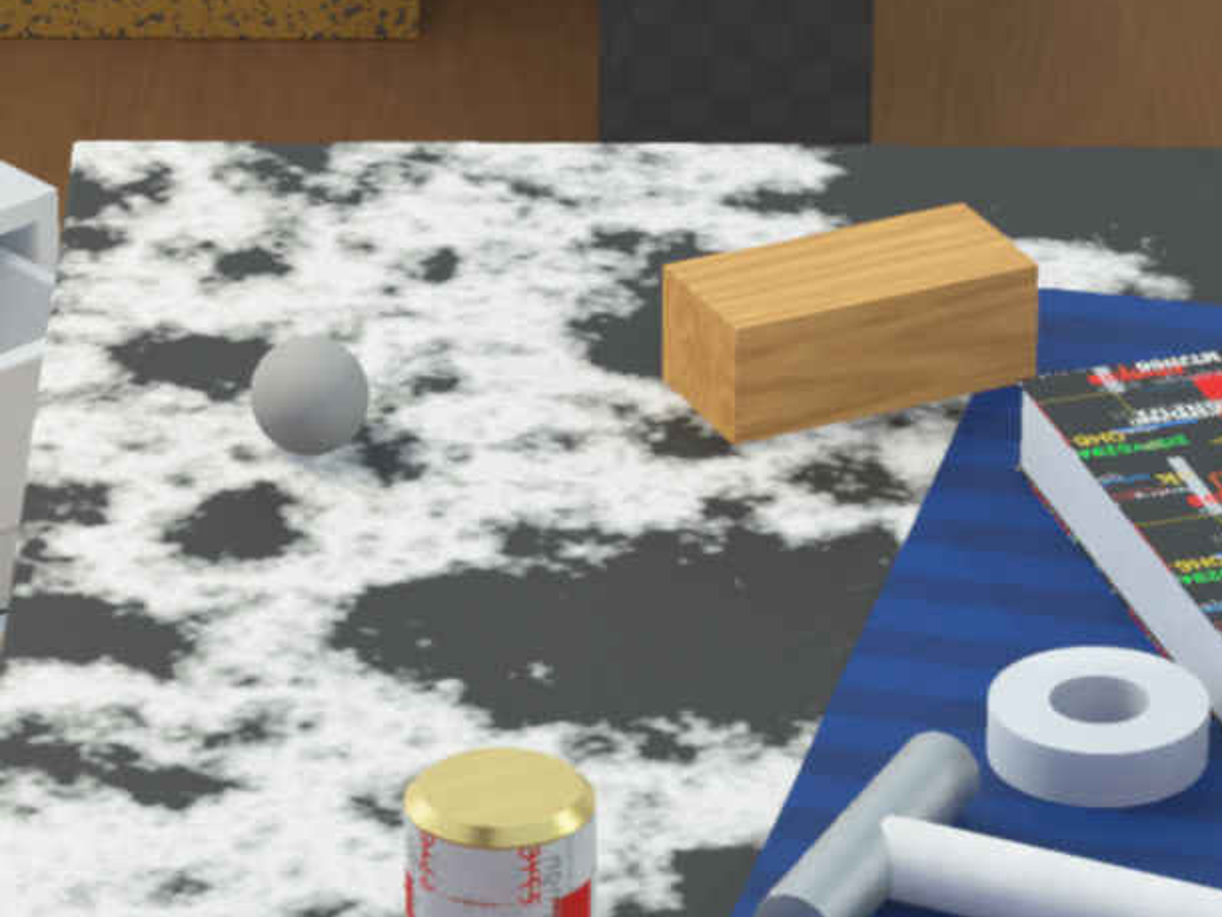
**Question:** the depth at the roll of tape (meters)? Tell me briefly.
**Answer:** About 2.48 m from the camera.

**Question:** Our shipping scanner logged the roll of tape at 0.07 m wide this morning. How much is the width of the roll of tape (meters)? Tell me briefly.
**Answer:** 0.07 m wide.

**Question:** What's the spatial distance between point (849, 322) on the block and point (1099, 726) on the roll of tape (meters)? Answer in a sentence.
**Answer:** I get 0.27 m.

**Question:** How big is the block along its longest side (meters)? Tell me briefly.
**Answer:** 0.13 m.

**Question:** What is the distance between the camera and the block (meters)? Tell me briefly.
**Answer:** 2.8 m from the camera.

